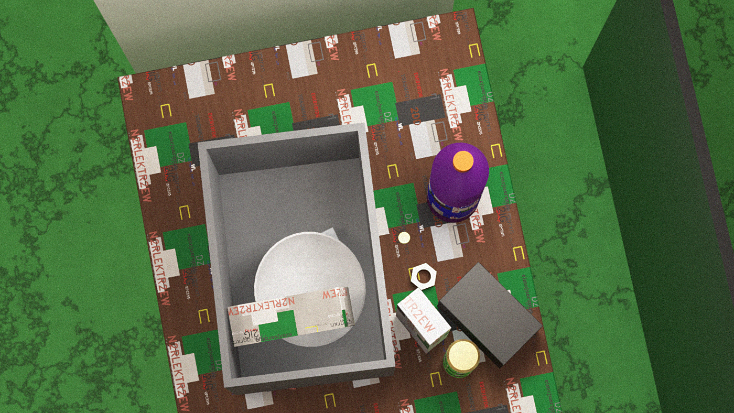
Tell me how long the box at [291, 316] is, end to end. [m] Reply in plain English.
The span of the box at [291, 316] along its longest direction is 0.19 m.

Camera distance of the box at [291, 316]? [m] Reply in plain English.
In camera coordinates, the box at [291, 316] has a depth of 2.51 m.

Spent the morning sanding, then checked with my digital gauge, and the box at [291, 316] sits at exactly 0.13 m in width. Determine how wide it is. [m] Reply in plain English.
The physical width of the box at [291, 316] comes out to 0.13 m.

